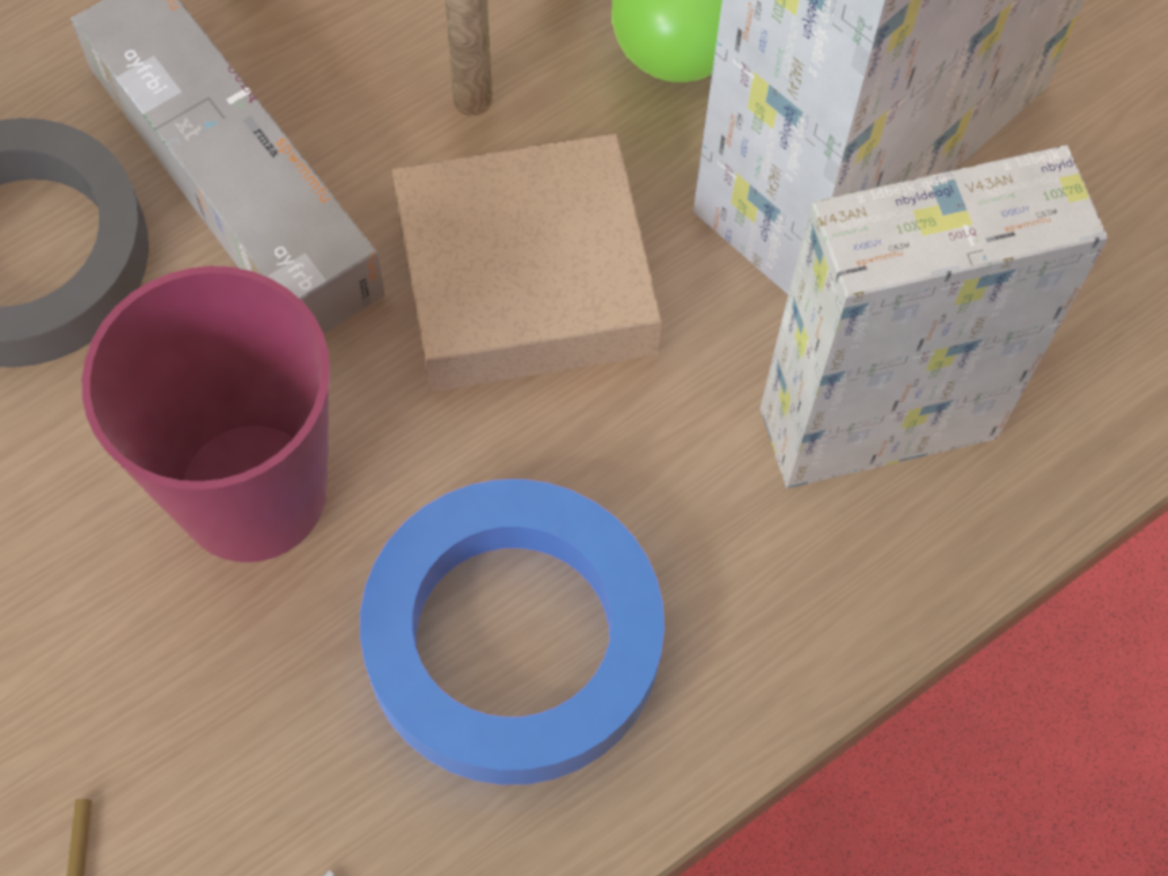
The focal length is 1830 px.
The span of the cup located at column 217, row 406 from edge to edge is 113 millimeters.
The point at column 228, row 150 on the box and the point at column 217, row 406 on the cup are 112 millimeters apart.
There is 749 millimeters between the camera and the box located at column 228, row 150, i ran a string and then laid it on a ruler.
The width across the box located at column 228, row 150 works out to 48 millimeters.
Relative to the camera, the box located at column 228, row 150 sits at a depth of 749 millimeters.
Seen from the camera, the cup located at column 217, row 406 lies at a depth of 720 millimeters.
